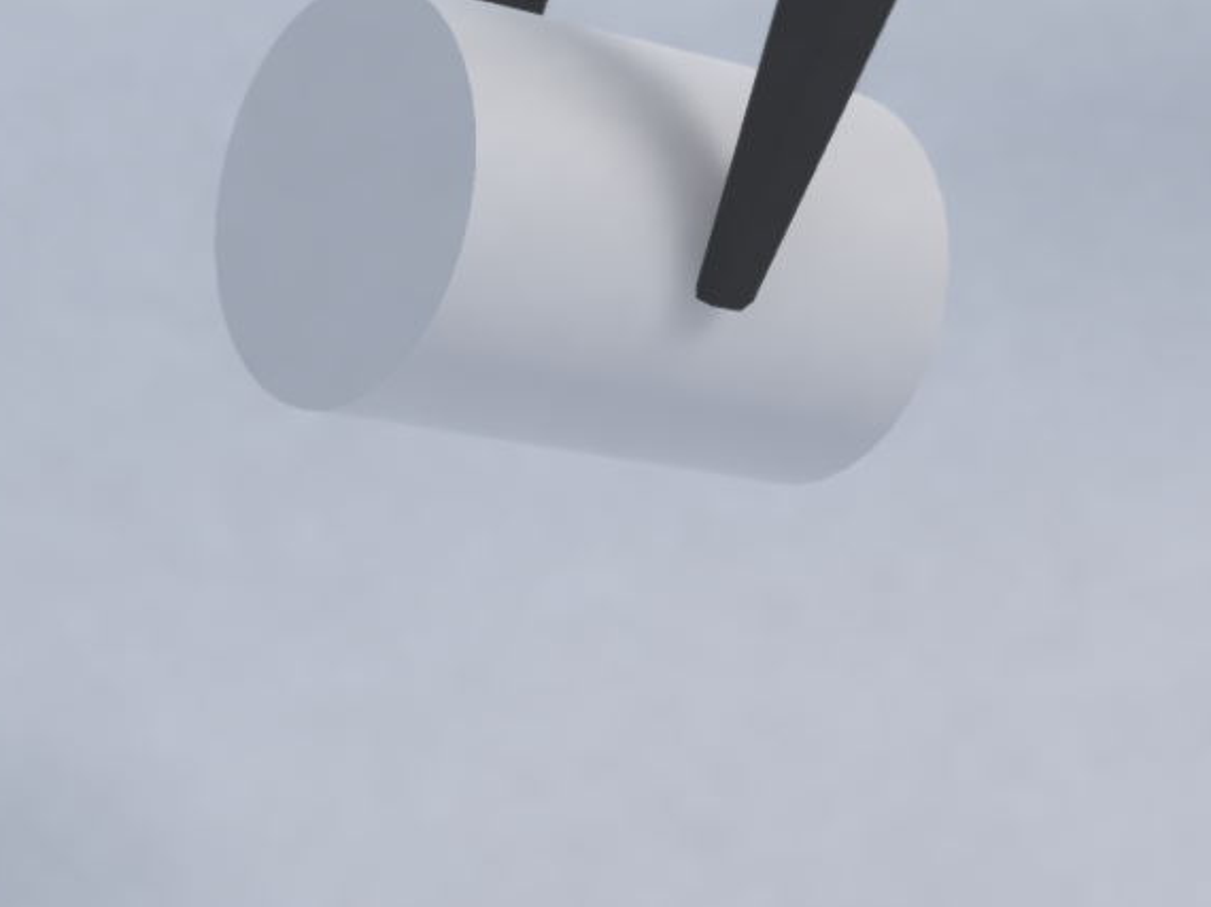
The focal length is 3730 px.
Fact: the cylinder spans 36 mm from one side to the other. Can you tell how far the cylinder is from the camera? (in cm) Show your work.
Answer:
Actual size = 3.6 cm (as stated)
Edges: (532, 444), (632, 39)
Apparent size = √((632 − 532)² + (444 − 39)²) = 417 px
Distance = focal length × actual size ÷ apparent size = 3730 × 3.6 ÷ 417 = 32.2 cm
